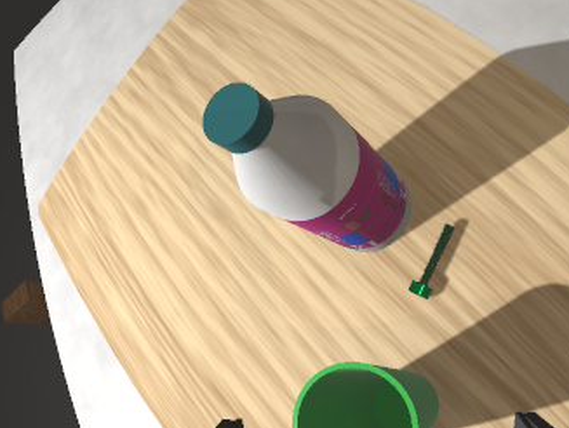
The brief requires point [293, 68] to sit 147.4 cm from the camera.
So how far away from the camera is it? about 44.3 cm
